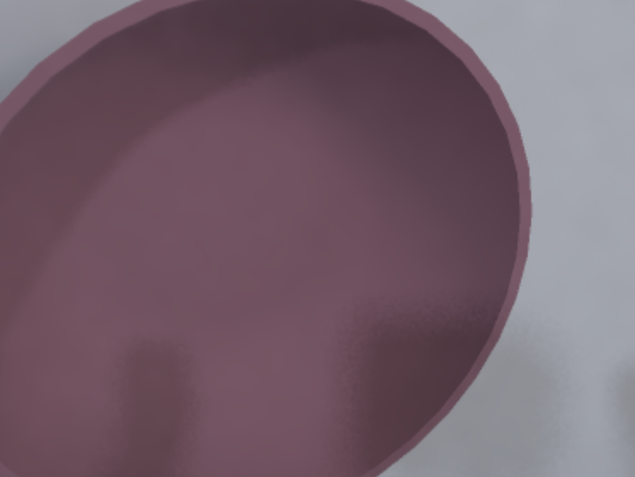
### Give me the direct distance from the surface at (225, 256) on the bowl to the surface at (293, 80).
4.5cm.

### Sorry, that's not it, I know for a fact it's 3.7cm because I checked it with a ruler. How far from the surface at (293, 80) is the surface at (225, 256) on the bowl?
3.7cm.

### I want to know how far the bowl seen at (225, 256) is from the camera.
16.2cm.

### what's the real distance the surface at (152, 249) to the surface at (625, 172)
11.3cm.

